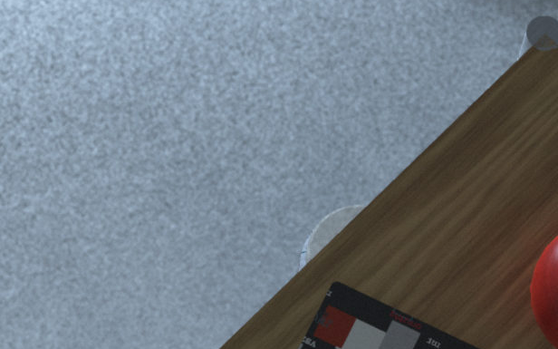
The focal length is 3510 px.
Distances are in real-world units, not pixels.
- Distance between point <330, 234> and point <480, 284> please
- around 0.36 metres
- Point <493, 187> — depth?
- around 1.81 metres
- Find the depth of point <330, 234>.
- around 2.14 metres
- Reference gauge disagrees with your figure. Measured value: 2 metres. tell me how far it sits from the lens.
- 2 metres
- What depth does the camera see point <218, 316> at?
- around 2.13 metres
